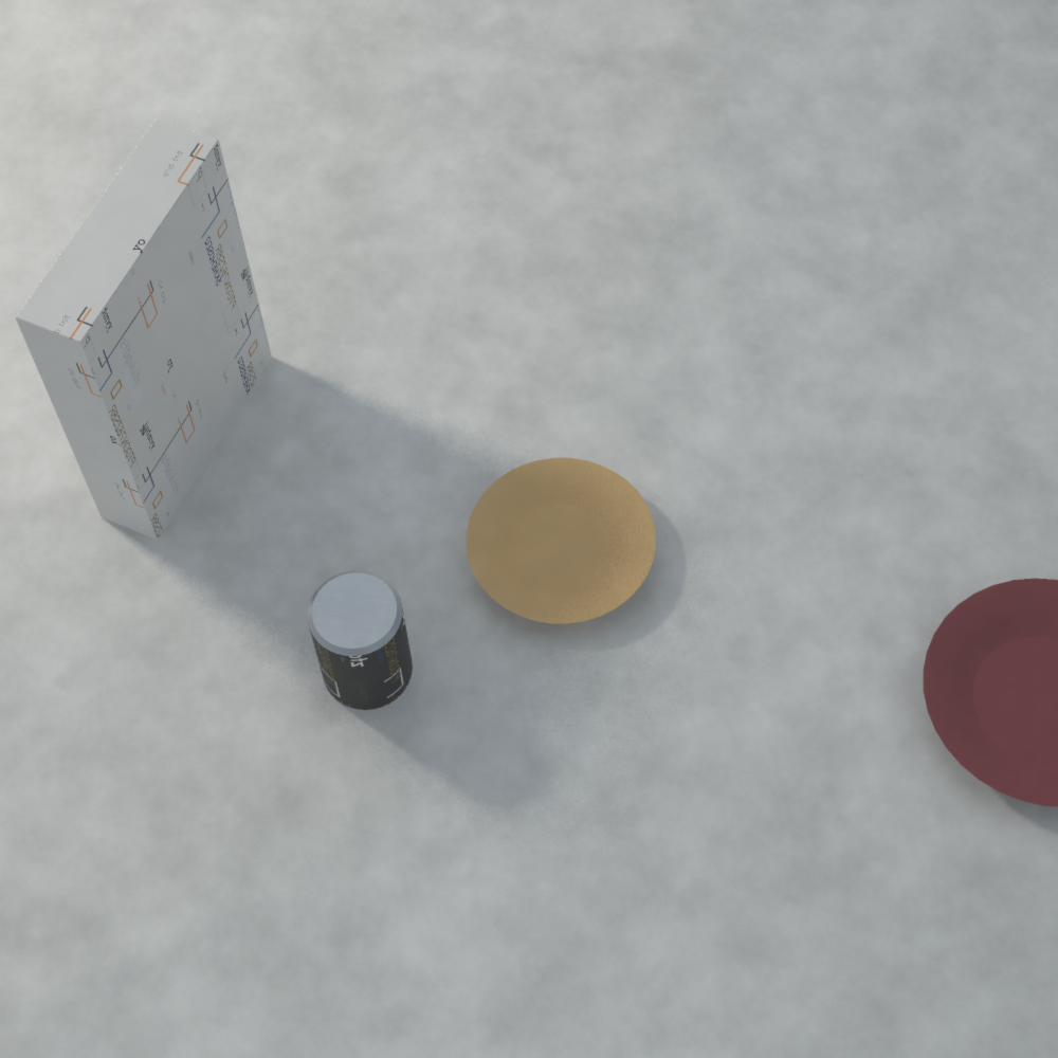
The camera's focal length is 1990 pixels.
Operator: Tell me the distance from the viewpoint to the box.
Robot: It's about 5.1 feet away.
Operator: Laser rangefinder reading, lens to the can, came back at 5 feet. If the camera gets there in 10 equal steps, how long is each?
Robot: That comes to 0.5 feet.
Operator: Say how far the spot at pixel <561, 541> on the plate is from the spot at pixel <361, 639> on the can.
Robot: 0.8 feet
